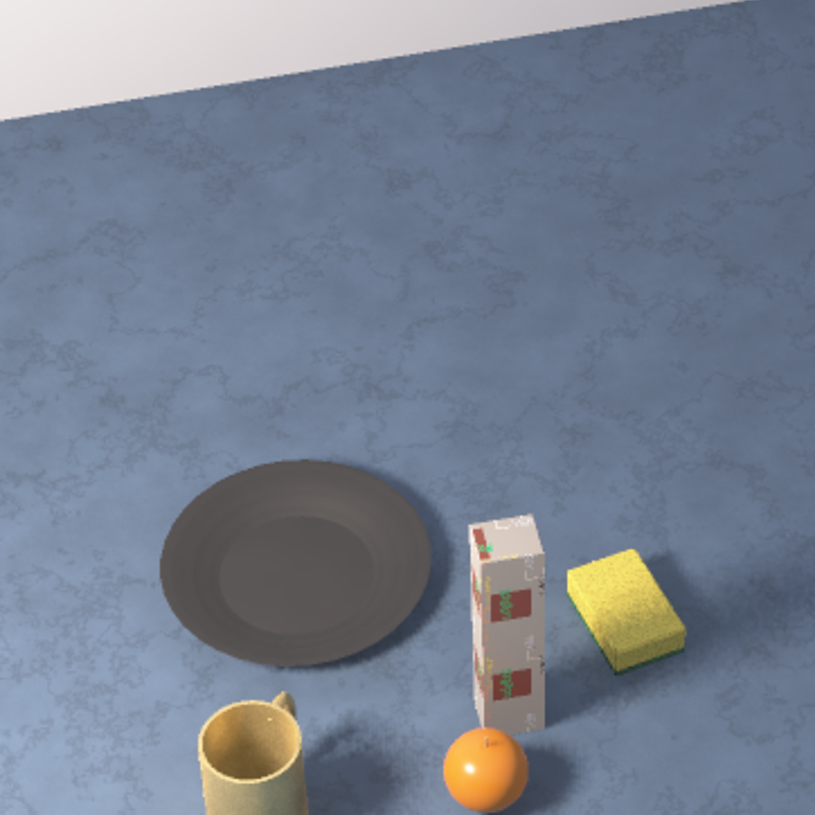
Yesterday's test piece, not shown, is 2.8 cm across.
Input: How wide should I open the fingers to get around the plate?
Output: 22 cm.
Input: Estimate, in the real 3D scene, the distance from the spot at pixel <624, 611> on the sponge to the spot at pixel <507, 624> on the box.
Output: 17 cm.
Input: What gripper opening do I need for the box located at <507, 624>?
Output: 5 cm.
